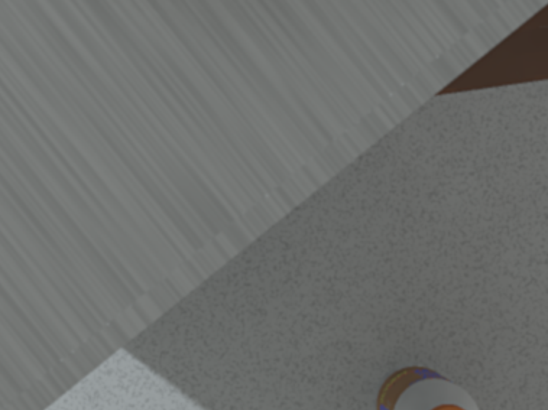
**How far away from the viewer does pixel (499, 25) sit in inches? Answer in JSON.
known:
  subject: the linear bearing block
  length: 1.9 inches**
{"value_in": 14}

